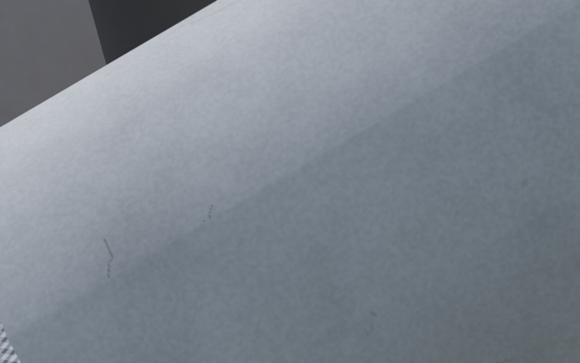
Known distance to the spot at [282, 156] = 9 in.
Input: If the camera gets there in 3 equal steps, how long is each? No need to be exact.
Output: That comes to 3 in.
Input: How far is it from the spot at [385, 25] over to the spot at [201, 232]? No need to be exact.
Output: I get 2 in.
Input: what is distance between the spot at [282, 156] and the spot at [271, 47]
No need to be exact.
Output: 1 in
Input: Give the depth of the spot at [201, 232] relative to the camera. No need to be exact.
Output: The camera is 9 in from the spot at [201, 232].
